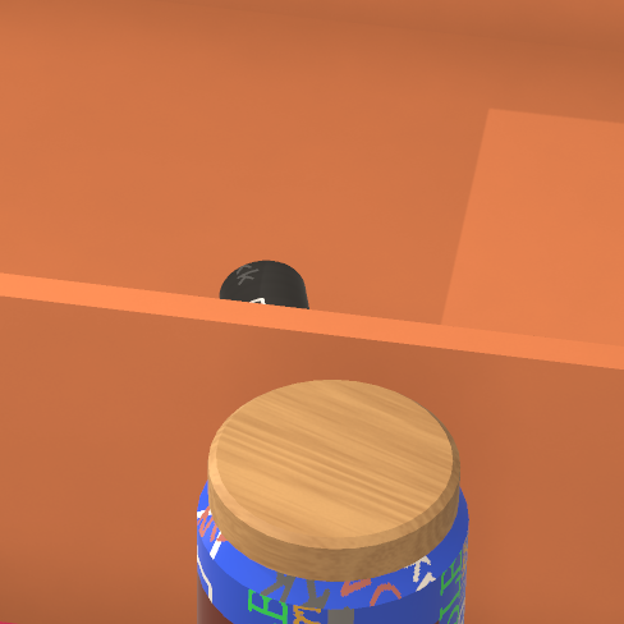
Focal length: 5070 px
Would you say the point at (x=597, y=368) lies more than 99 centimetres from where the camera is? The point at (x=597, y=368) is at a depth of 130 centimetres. yes
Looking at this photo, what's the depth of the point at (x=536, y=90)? 158 centimetres
